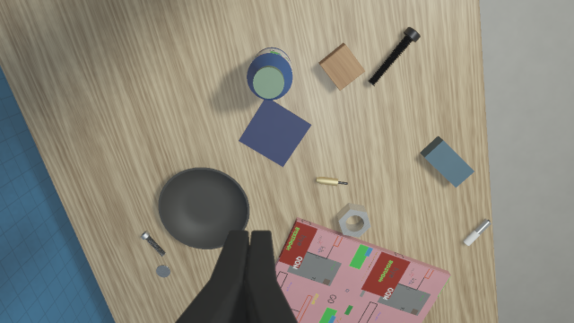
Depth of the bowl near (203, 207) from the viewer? 570 millimetres
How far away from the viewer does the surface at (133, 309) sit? 631 millimetres
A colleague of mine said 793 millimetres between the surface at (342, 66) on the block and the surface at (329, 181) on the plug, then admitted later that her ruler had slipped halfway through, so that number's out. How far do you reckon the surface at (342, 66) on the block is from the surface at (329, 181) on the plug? 150 millimetres
